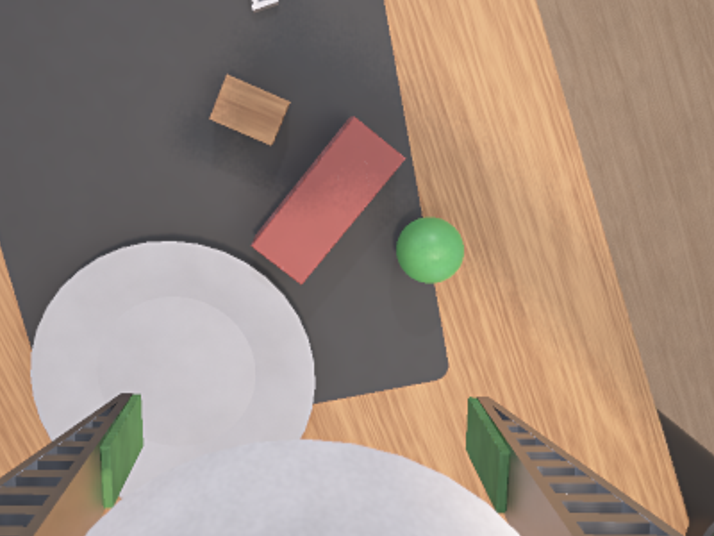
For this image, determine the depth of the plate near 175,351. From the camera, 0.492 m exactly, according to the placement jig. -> 0.492 m.
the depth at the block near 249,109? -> Roughly 0.423 m.
